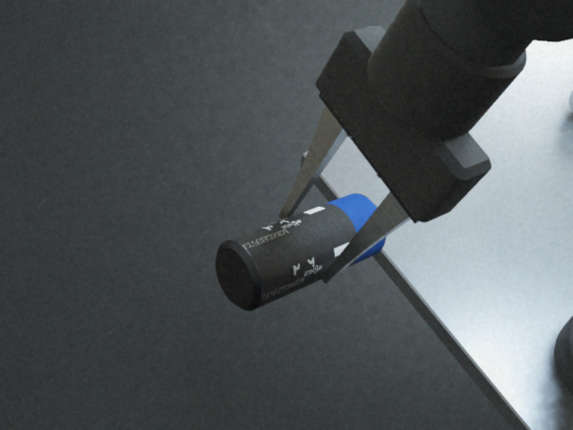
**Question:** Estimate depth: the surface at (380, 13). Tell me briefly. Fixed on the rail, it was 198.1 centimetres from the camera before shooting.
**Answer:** The depth is 198.1 centimetres.

